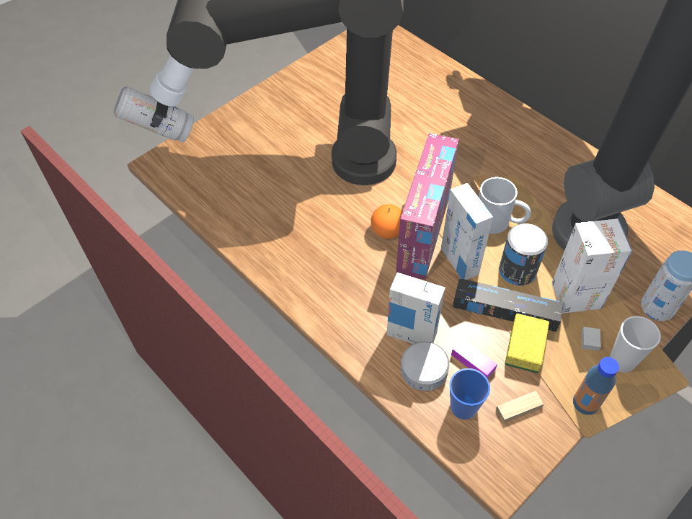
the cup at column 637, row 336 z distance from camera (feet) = 4.2
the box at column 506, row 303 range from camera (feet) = 4.4
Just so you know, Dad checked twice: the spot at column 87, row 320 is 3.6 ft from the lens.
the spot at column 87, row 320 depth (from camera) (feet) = 3.6
